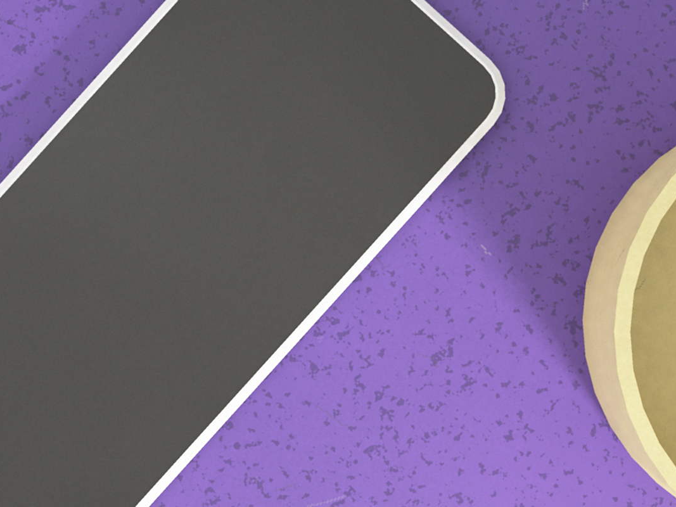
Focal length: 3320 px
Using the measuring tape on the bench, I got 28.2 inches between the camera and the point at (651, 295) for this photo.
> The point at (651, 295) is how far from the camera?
28.2 inches
